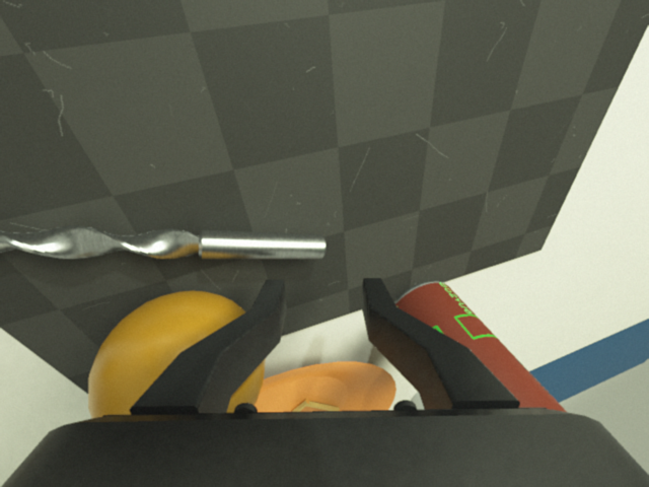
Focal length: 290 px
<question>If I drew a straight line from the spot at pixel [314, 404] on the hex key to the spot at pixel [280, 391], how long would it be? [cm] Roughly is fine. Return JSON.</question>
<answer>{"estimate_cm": 4}</answer>
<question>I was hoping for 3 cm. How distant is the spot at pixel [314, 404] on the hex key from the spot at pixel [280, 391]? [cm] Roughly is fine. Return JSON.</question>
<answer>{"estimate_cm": 4}</answer>
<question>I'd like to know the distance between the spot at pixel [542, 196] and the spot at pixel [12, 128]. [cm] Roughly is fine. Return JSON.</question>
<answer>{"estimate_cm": 26}</answer>
